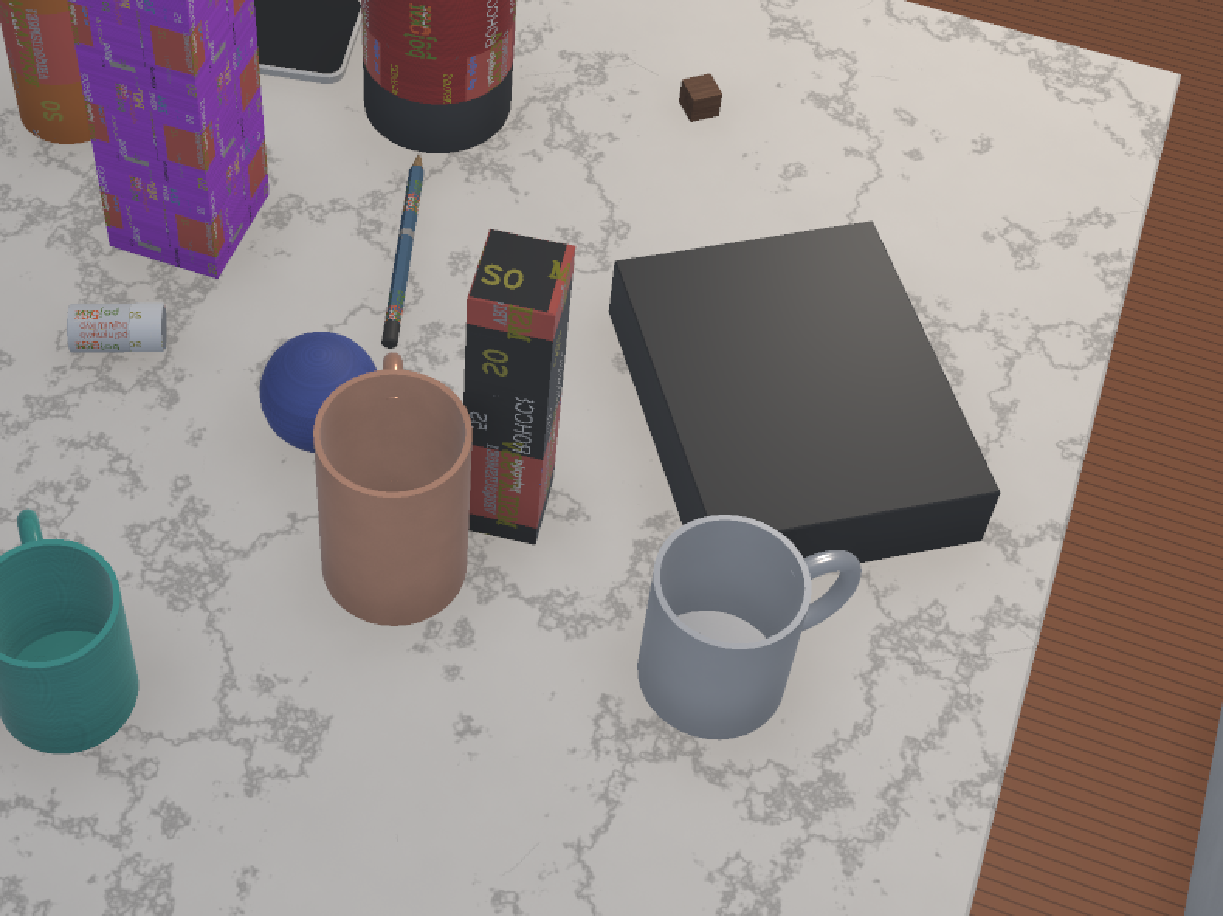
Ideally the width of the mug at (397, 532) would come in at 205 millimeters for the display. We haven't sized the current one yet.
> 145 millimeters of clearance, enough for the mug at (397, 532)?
Yes
